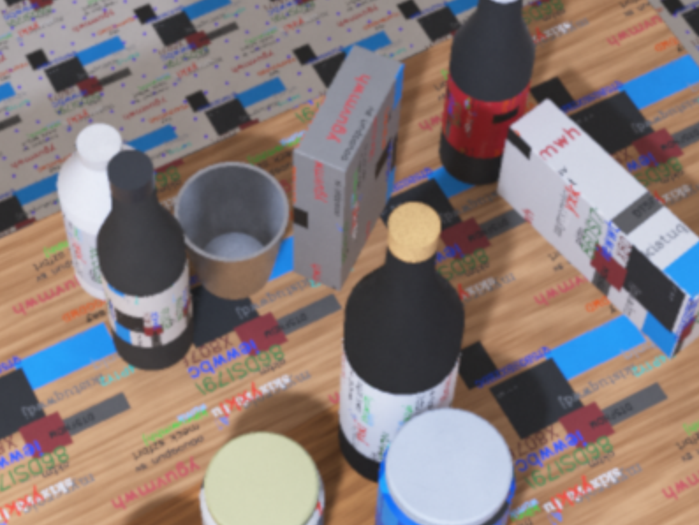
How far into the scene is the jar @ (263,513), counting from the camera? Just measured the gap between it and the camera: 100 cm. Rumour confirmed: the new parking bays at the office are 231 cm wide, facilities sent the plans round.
100 cm.

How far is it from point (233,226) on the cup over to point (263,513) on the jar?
23 cm.

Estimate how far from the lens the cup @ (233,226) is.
117 cm.

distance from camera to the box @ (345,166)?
104 cm.

